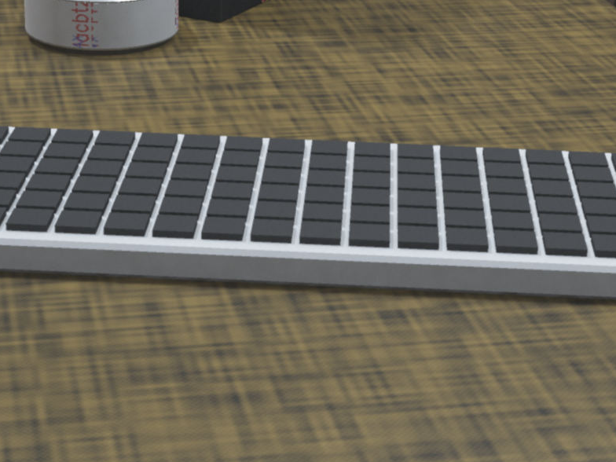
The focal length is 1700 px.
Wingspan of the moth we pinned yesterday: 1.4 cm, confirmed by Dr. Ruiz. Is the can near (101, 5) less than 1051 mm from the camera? yes
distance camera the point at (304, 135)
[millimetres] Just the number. 814
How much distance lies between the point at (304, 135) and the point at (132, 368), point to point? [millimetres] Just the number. 251
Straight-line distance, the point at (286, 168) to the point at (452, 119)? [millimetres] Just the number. 143
